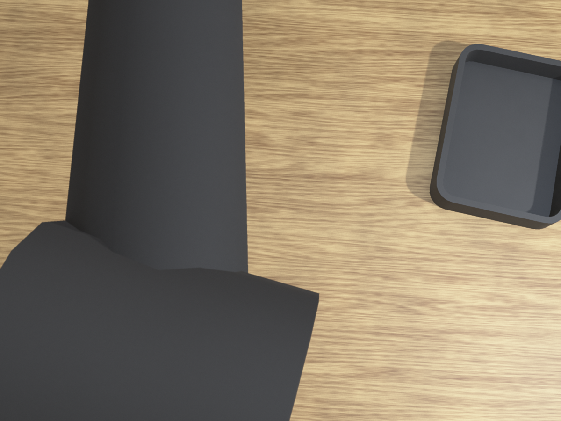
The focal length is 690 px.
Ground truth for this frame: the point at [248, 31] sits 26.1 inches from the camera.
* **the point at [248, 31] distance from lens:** 26.1 inches.
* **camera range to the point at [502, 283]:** 24.1 inches.
